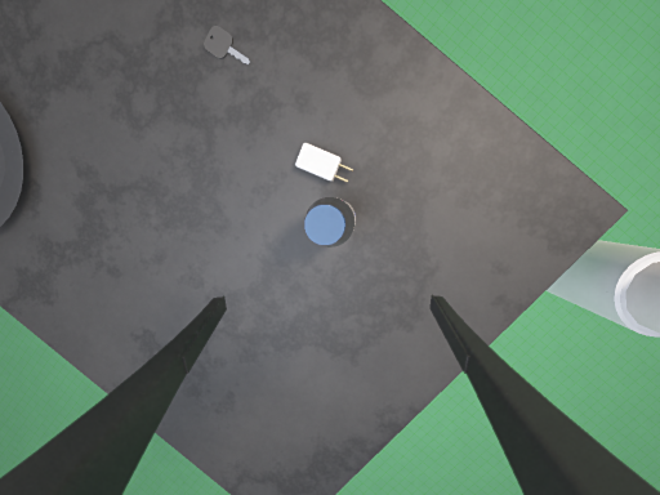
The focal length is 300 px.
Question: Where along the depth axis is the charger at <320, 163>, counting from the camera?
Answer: 31.8 centimetres

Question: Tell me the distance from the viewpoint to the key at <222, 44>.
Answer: 32.6 centimetres

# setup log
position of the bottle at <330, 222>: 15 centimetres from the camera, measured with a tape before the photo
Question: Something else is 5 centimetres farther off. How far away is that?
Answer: 20 centimetres

